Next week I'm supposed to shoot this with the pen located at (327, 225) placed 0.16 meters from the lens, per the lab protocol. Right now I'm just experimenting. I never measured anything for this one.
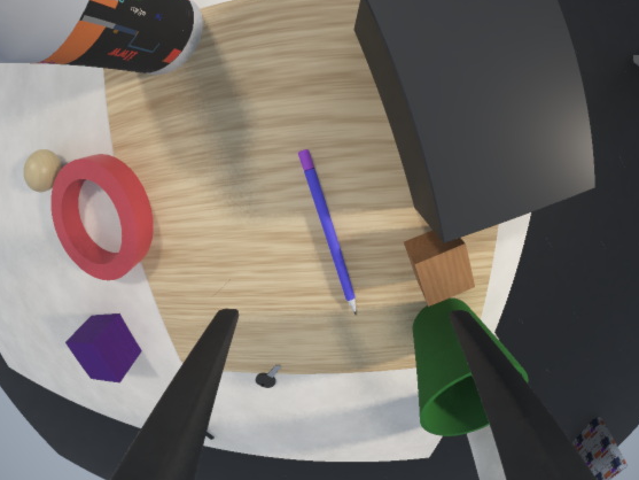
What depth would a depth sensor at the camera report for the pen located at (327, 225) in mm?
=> 207 millimeters
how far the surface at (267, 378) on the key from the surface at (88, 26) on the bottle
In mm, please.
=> 308 millimeters
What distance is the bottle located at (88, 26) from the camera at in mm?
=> 75 millimeters
